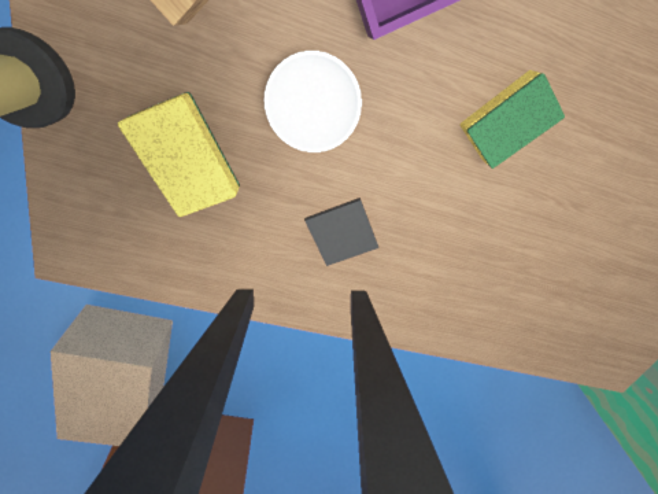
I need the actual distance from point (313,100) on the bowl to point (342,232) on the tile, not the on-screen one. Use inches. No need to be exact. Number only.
6
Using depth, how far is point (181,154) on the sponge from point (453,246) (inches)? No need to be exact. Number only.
14
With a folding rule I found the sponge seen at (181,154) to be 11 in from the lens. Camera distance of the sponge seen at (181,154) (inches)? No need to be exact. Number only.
11
